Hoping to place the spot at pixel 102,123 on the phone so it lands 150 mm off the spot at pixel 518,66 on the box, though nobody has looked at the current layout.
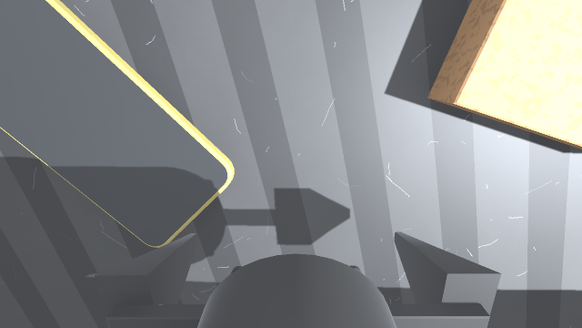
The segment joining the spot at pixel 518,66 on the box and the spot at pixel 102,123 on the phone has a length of 189 mm.
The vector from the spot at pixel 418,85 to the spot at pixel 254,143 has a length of 89 mm.
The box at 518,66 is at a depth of 111 mm.
